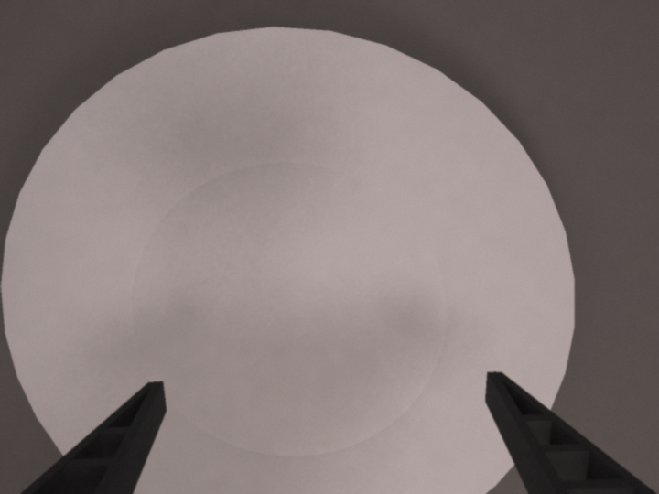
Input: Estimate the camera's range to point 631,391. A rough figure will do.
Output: 29 cm
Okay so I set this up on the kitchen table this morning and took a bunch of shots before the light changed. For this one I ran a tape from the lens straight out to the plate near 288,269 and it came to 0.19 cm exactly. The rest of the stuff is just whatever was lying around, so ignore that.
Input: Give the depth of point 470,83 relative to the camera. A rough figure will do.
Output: 25 cm
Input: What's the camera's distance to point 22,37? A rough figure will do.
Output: 25 cm
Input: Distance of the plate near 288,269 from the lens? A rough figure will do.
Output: I think there's been a mix-up: it looks like 27 cm, not 0.19 cm.
